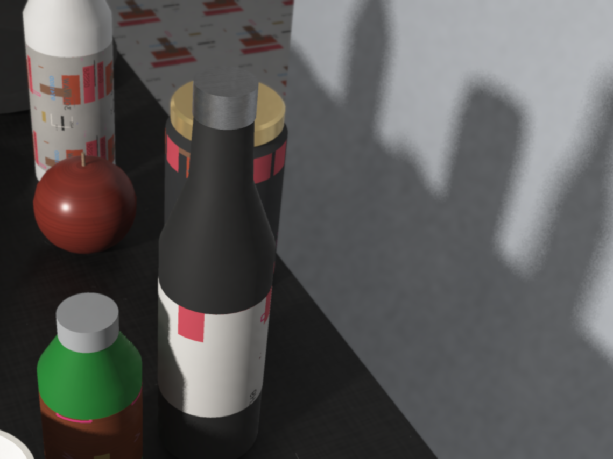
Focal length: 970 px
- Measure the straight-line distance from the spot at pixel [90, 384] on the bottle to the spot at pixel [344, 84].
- 0.791 meters
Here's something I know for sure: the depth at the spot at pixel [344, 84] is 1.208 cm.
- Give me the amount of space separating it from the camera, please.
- 1.208 cm can't be right. It looks like about 1.208 meters.
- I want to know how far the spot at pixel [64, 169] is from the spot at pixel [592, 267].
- 0.481 meters
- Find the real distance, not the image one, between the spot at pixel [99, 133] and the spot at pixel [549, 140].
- 0.412 meters
